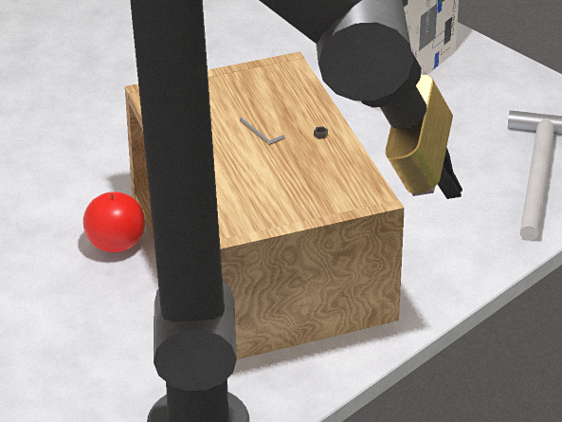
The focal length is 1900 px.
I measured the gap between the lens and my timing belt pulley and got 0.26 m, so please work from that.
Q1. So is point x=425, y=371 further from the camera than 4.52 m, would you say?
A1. no

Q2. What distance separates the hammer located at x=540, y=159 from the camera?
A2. 2.69 m

